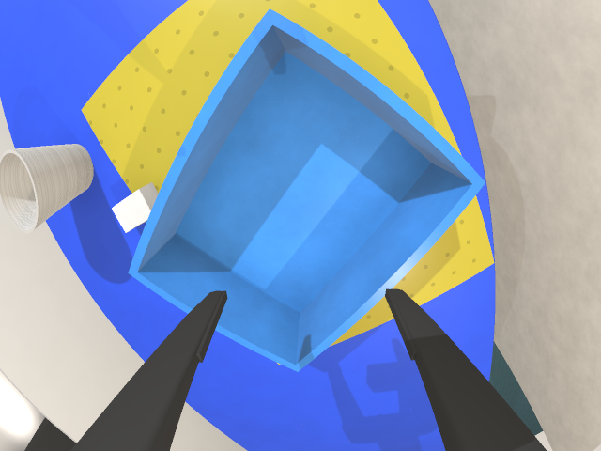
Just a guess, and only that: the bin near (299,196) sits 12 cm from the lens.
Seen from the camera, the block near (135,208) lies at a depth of 22.8 cm.
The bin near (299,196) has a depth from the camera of 24 cm.
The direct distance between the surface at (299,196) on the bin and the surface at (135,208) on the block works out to 15.2 cm.
